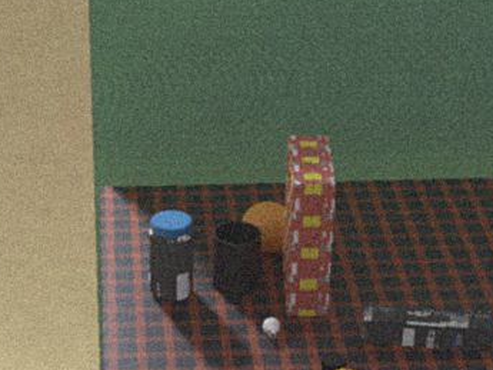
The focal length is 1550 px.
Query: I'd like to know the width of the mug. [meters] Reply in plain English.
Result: The width across the mug works out to 0.07 meters.
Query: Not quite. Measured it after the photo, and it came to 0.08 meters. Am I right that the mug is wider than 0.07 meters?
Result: yes
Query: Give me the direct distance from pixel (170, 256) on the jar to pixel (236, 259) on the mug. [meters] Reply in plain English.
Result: In the real scene, pixel (170, 256) on the jar and pixel (236, 259) on the mug are separated by 0.11 meters, point to point.
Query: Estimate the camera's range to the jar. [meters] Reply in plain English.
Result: The z-distance from the camera to the jar is 2.6 meters.
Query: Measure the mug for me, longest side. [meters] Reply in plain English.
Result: The longest visible dimension of the mug is 0.13 meters.
